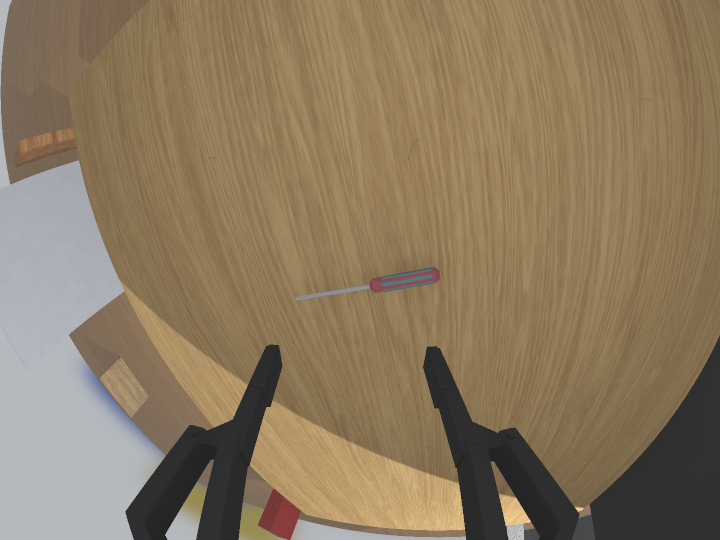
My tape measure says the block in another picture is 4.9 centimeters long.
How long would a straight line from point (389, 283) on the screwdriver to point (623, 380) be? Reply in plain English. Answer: Approximately 30.4 centimeters.
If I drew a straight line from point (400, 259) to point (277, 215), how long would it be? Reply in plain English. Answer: It's about 9.8 centimeters.
